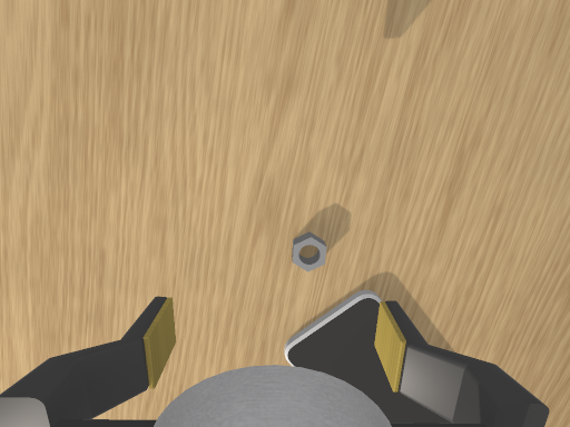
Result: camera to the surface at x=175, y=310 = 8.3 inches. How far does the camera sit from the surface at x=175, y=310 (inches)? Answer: 8.3 inches.
